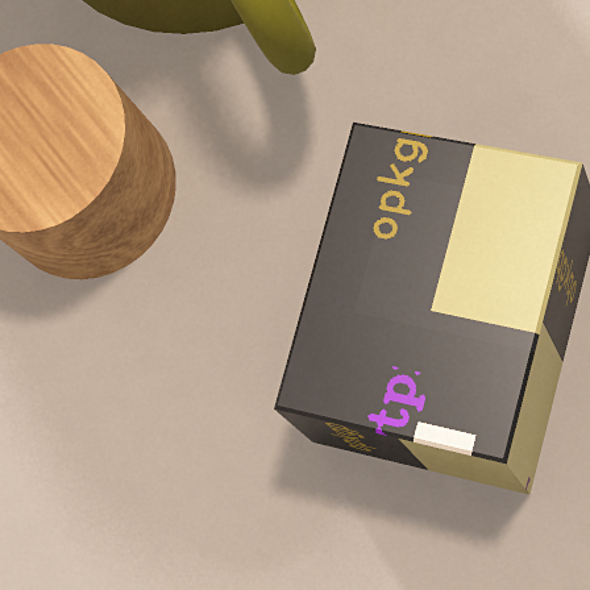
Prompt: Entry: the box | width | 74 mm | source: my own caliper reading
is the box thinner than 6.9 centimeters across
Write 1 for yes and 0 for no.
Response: 0

